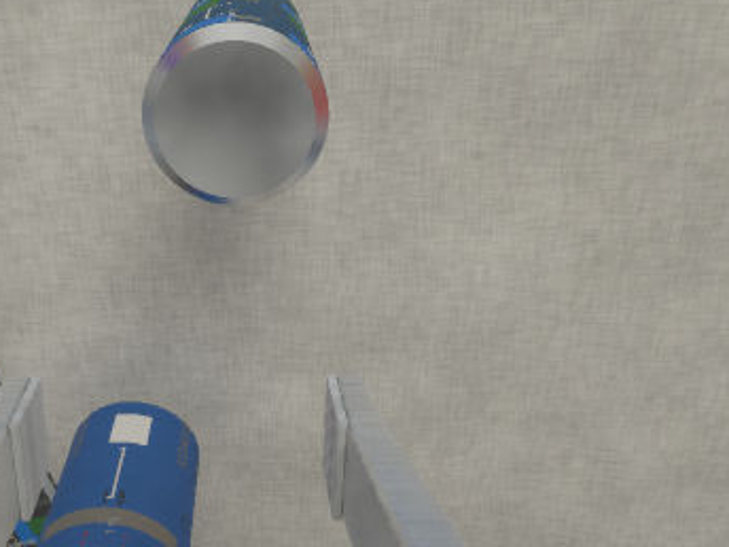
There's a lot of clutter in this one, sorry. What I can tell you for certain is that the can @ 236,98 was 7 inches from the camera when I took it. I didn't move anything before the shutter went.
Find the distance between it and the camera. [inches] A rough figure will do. The camera is 7 inches from the can @ 236,98.
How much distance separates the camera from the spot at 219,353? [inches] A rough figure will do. Depth: 14 inches.
